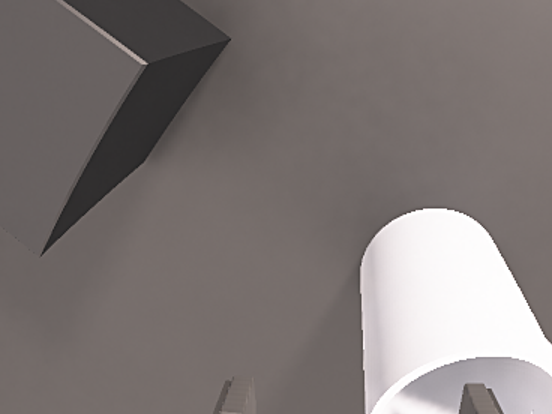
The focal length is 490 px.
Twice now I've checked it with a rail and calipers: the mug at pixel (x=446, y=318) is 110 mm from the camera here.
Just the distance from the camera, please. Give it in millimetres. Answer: 110 mm.
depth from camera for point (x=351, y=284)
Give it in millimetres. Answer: 185 mm.
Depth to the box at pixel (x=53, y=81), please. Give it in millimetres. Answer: 92 mm.
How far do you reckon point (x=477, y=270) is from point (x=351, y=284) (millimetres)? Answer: 64 mm.
